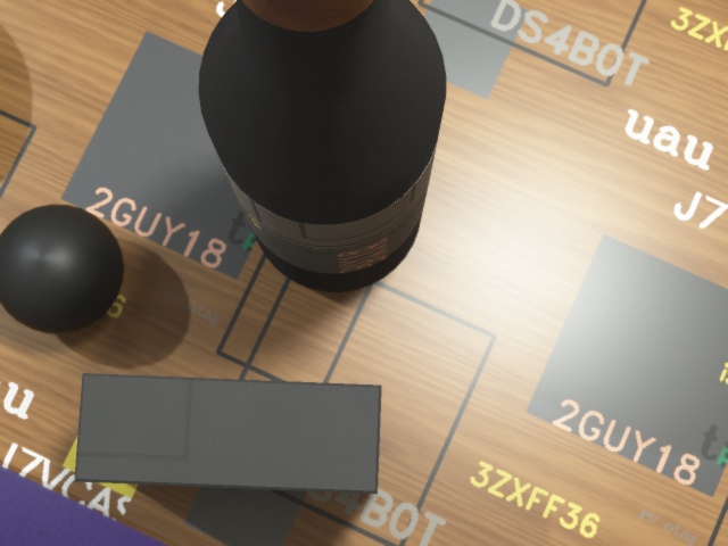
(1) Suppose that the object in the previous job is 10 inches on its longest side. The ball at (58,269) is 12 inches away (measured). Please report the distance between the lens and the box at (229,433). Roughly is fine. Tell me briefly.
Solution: The depth is 11 inches.
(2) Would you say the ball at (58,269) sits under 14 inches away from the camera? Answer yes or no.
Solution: yes
